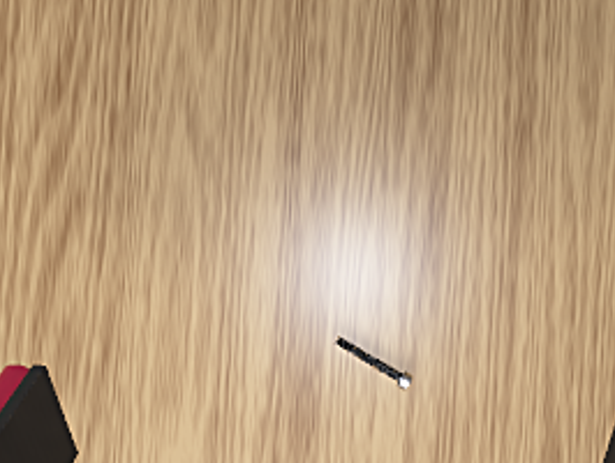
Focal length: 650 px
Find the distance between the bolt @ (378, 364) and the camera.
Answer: 17.2 centimetres
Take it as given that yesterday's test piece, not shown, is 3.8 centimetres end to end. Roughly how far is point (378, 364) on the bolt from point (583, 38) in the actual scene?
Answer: 10.7 centimetres
